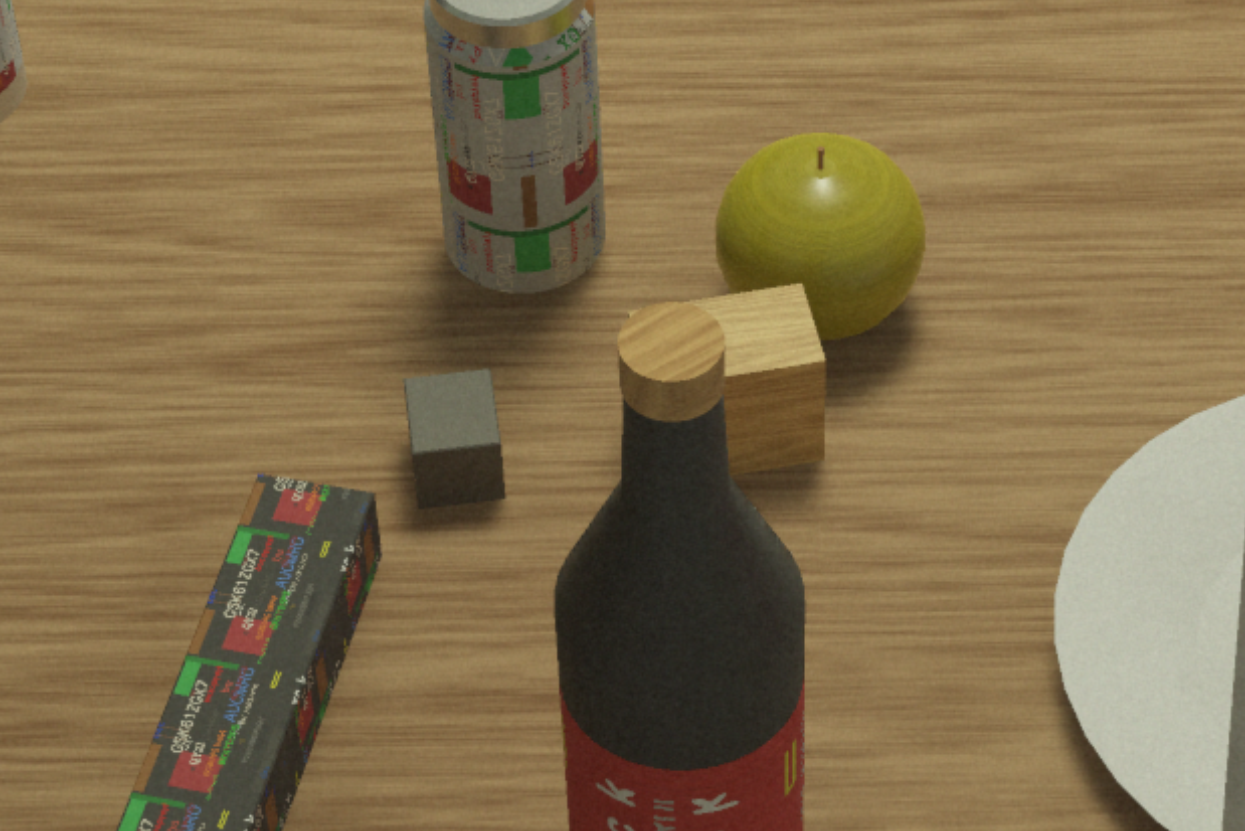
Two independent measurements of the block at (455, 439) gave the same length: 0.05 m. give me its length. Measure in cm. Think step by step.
Physical span: about 5.0 cm, as given
No estimate is needed, so the answer is 5.0 cm.
